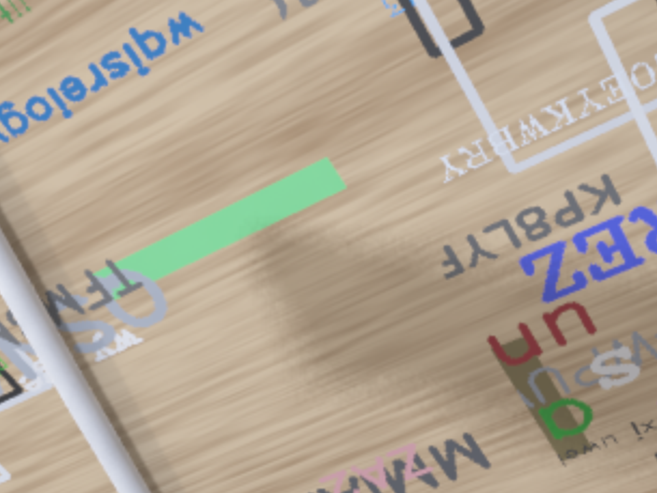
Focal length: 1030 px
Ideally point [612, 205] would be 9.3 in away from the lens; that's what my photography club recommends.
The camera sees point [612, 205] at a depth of 8.6 in.
